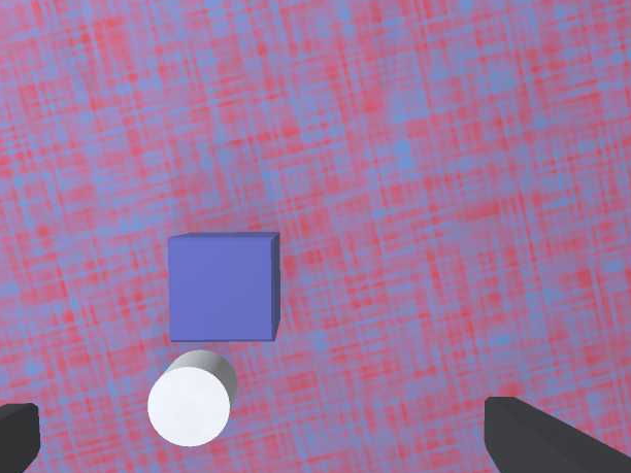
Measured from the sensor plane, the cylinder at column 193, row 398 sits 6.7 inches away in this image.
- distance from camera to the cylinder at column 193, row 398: 6.7 inches
